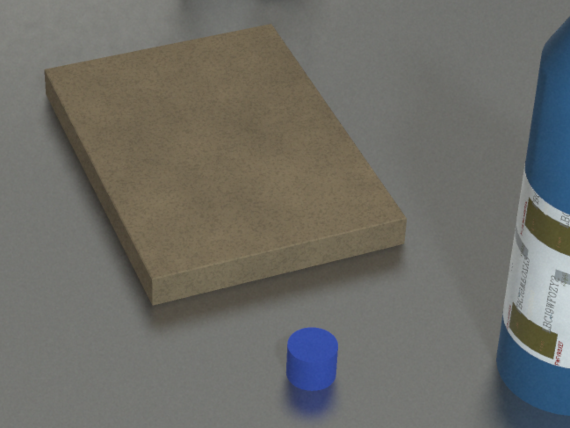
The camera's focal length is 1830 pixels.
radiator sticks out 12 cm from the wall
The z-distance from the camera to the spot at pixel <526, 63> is 141 cm.
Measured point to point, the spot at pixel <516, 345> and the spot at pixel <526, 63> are 36 cm apart.
